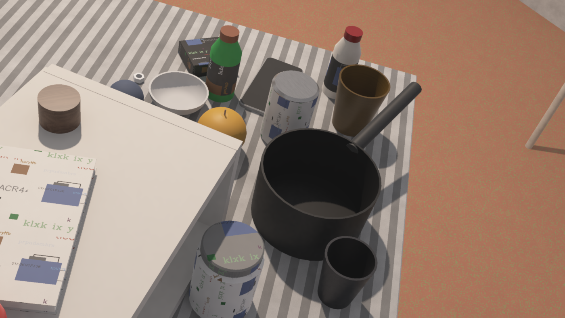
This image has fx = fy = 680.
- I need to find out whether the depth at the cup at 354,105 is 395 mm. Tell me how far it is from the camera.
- 1077 mm.
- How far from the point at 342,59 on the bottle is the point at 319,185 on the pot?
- 236 mm.
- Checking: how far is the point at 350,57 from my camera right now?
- 1134 mm.
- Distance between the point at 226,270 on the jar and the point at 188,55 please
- 508 mm.
